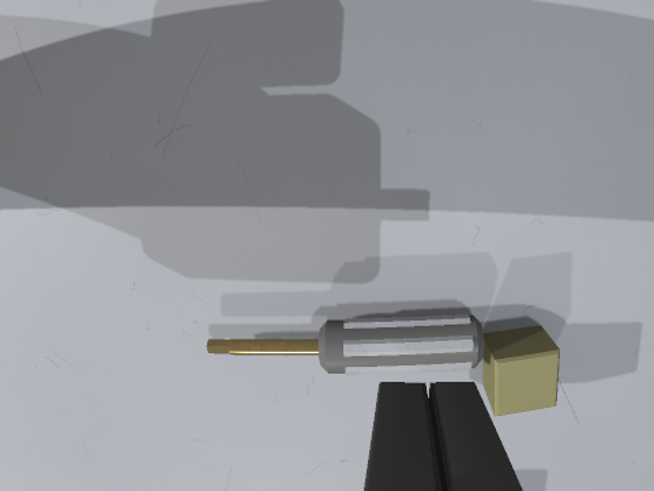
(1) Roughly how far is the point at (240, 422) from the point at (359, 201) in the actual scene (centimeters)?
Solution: 11.9 centimetres.
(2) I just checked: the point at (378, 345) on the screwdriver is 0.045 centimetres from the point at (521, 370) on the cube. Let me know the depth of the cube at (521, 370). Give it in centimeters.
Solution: 15.3 centimetres.
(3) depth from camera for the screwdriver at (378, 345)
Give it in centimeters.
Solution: 16.1 centimetres.
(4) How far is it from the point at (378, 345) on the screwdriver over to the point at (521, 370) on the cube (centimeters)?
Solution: I think there's been a mix-up: it looks like 5.5 centimetres, not 0.045 centimetres.
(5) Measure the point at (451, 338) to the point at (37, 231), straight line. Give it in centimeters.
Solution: 19.7 centimetres.
